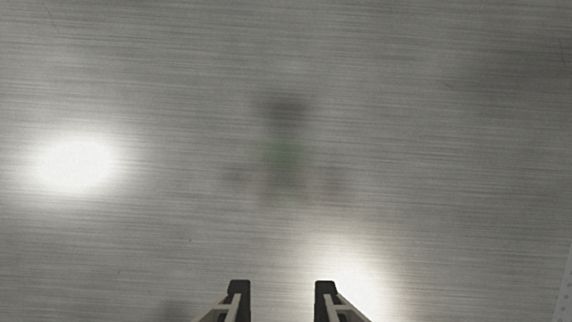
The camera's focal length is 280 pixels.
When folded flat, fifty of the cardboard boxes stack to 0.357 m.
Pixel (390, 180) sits 0.159 m from the camera.
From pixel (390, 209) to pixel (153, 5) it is 0.165 m.
